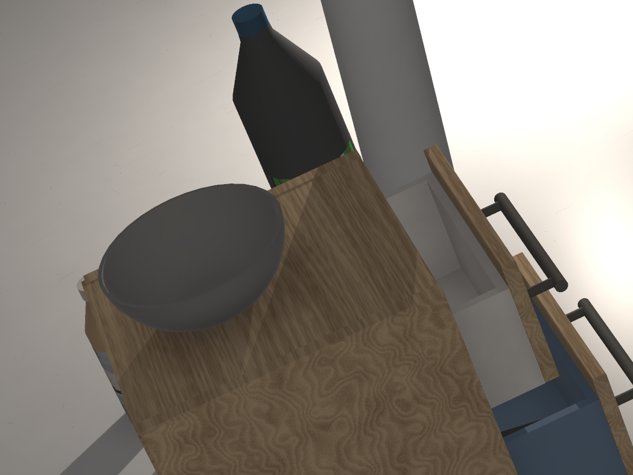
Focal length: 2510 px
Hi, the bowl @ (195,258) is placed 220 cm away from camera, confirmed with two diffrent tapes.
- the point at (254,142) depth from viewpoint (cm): 254
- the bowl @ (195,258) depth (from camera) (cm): 220
